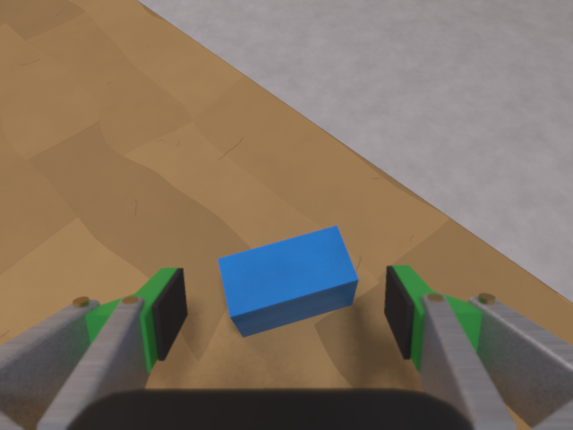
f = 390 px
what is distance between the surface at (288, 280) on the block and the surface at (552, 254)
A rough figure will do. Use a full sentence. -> Between the surface at (288, 280) on the block and the surface at (552, 254), the distance is 91 cm.
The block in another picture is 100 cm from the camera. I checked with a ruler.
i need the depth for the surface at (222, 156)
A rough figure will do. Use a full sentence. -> The distance between the lens and the surface at (222, 156) is 27 cm.
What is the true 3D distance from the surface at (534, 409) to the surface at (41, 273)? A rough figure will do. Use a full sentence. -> The segment joining the surface at (534, 409) and the surface at (41, 273) has a length of 25 cm.
